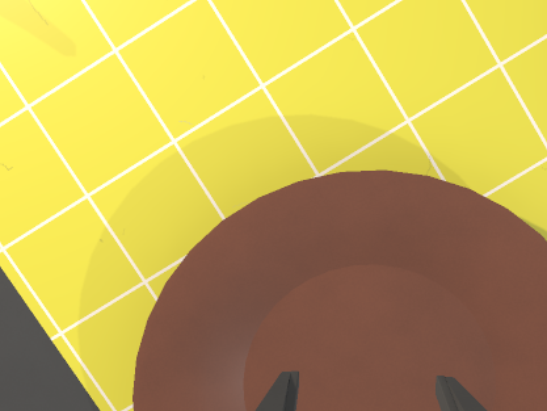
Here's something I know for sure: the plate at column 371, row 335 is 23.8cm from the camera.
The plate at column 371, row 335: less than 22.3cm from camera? Nope.
